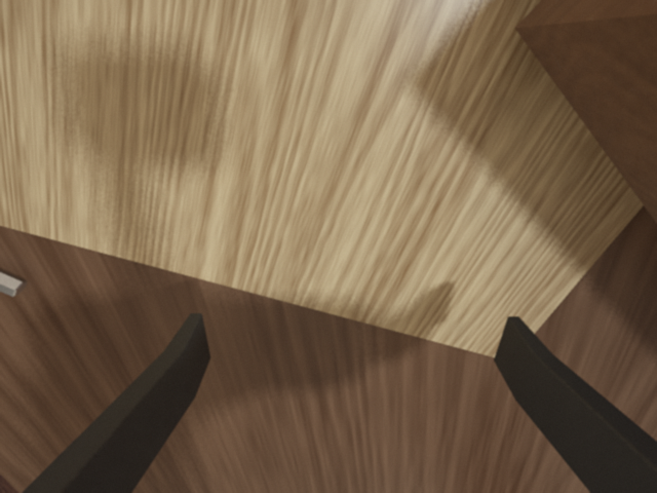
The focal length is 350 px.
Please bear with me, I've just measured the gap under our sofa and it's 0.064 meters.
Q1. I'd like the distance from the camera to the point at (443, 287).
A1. Its depth is about 0.146 meters.

